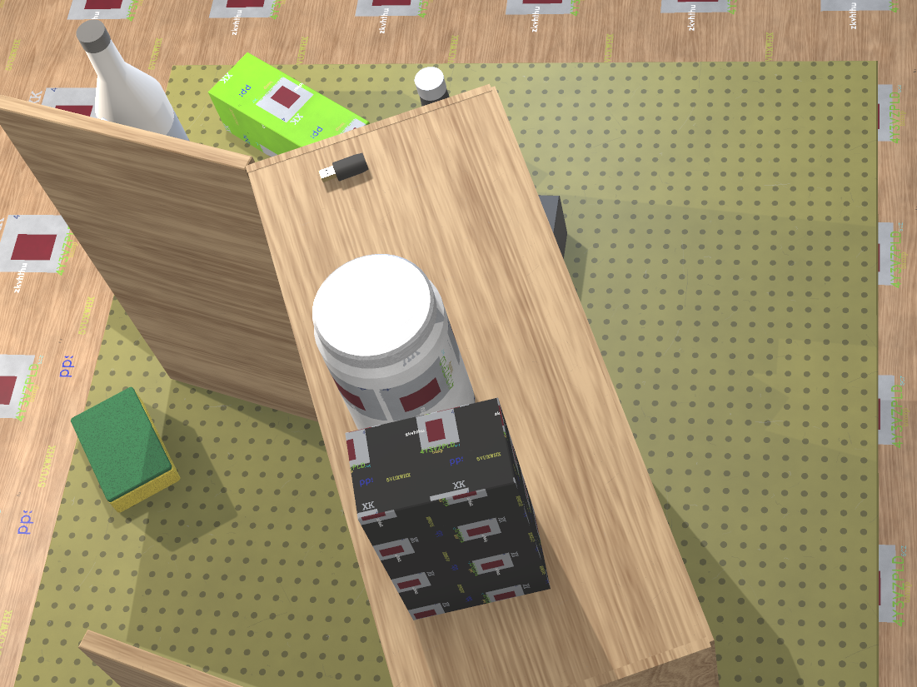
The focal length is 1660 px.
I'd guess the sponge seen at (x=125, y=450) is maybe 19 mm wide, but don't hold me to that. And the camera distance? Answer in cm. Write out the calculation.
Real size ≈ 7.7 cm
Edges: (92, 466), (158, 433)
Apparent size = √((158 − 92)² + (466 − 433)²) = 74 px
Depth = focal length × real size / apparent size = 1660 × 7.7 / 74 = 172.7 cm
